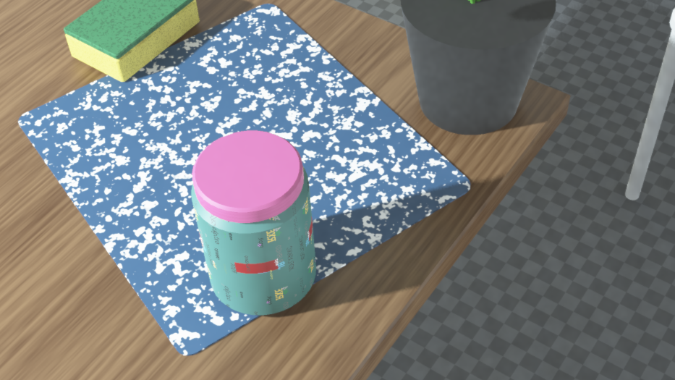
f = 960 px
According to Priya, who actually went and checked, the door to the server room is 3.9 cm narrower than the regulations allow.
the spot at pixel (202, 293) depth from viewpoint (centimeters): 73.4
